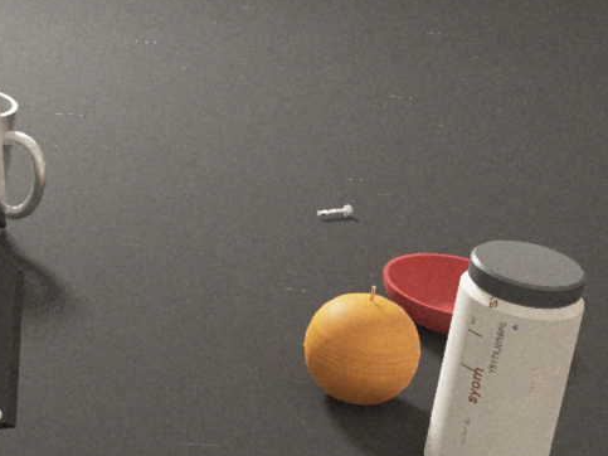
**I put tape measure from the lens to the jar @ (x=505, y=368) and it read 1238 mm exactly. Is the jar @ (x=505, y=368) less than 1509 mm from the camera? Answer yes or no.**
yes

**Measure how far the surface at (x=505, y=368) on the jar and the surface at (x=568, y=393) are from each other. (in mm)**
It comes to 225 mm.

